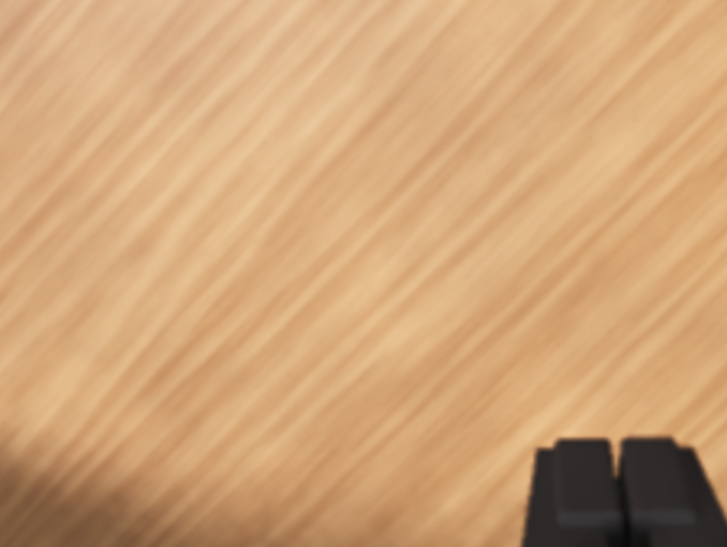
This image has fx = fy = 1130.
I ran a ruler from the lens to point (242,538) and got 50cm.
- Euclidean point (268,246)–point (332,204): 3.1cm
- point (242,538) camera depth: 50cm
